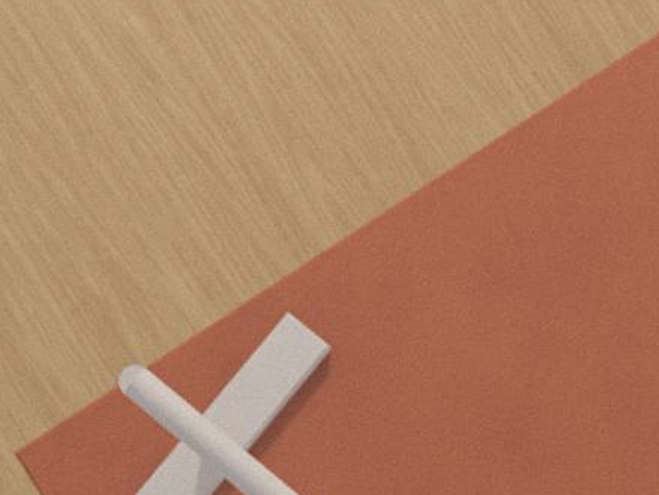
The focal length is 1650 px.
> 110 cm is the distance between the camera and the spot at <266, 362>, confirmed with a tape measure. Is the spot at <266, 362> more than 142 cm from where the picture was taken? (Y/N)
N
